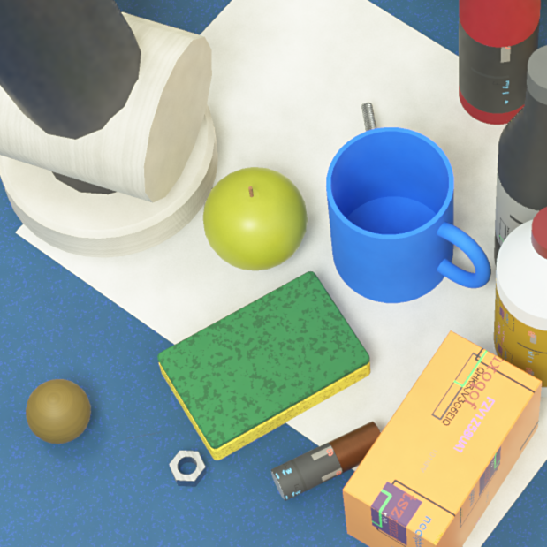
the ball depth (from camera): 1.37 metres
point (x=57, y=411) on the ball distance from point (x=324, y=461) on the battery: 0.17 metres
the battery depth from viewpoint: 1.37 metres
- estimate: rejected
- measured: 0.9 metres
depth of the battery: 0.9 metres
